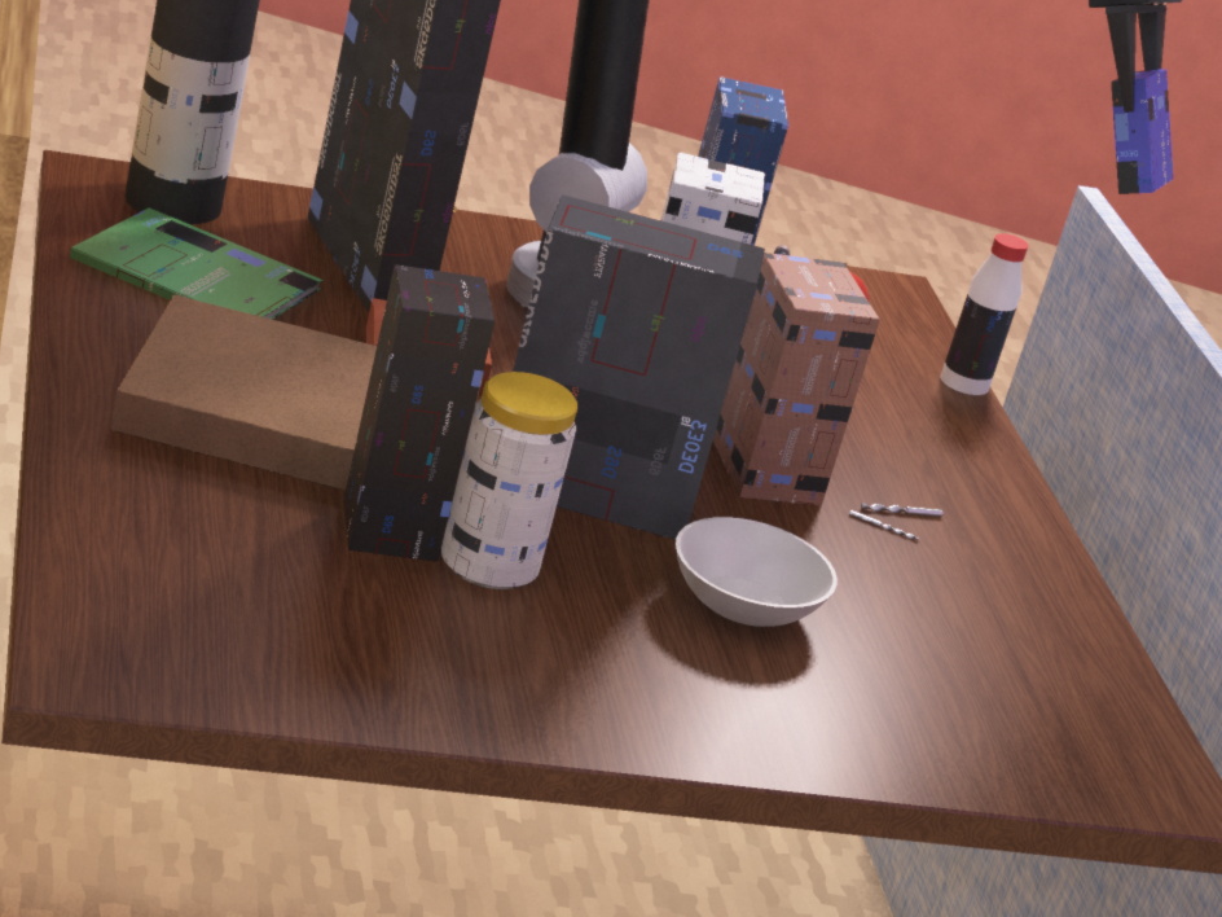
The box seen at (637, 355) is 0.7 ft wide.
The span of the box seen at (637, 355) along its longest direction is 1 ft.
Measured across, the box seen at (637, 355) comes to 0.7 ft.
